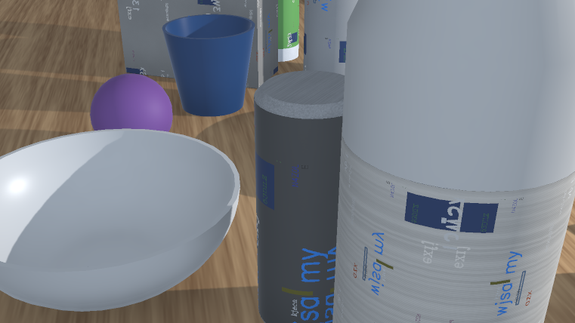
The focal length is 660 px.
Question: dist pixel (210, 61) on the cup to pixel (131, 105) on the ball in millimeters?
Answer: 106 millimetres

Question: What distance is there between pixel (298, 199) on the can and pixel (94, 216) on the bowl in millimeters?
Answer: 194 millimetres

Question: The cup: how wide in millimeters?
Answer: 71 millimetres

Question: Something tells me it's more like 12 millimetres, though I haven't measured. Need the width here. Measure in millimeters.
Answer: 71 millimetres

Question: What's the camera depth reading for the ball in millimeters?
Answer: 507 millimetres

